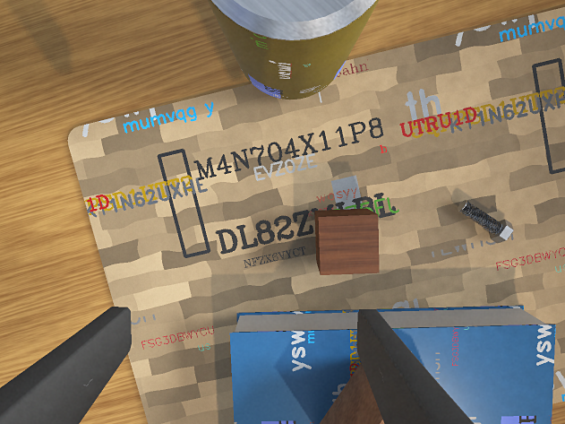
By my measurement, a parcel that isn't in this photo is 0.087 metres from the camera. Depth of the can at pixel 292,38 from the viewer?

Maybe 0.125 metres.

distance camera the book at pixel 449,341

Somewhere near 0.226 metres.

